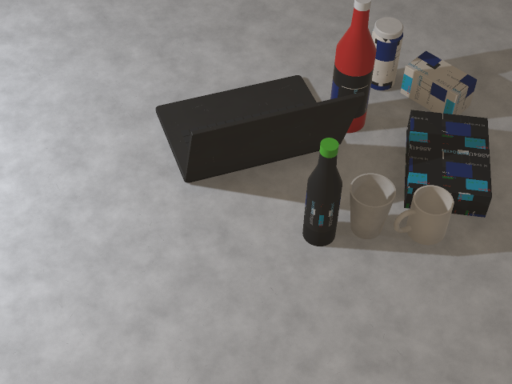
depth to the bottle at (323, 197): 1.47m
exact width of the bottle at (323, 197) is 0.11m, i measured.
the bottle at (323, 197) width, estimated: 0.11m
